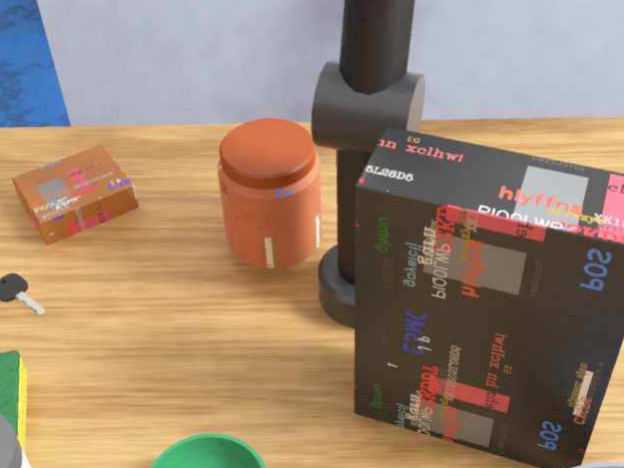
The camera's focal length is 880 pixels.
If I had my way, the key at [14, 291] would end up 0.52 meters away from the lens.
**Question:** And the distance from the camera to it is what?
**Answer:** 0.73 meters

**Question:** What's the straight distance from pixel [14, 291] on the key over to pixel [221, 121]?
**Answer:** 0.556 meters

